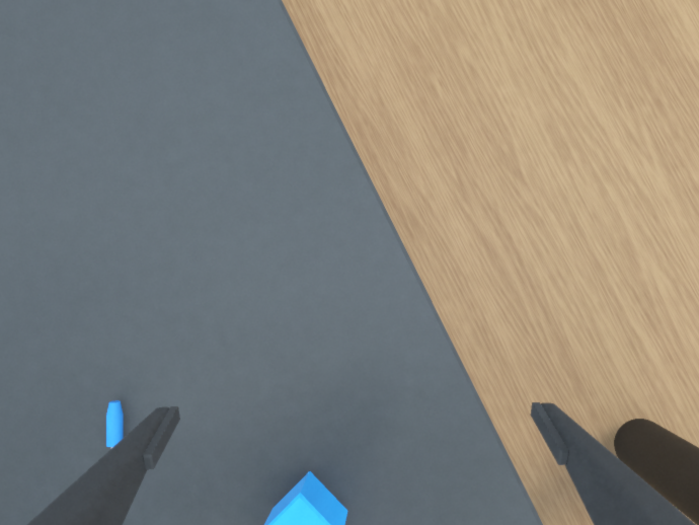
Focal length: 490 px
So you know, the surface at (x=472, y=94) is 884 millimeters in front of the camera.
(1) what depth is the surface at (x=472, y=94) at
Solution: It's 884 millimeters, as stated.
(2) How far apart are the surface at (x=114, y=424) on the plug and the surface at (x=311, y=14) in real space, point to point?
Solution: I get 872 millimeters.
